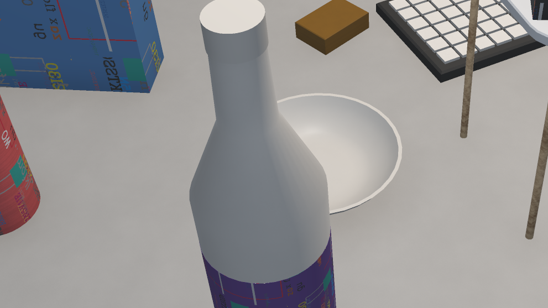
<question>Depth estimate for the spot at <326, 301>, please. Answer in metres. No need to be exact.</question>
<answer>0.52</answer>
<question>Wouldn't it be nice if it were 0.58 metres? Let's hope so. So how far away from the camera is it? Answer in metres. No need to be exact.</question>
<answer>0.52</answer>
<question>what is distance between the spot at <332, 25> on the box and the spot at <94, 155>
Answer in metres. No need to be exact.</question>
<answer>0.26</answer>
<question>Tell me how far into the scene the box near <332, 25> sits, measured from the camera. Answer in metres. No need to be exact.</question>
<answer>0.86</answer>
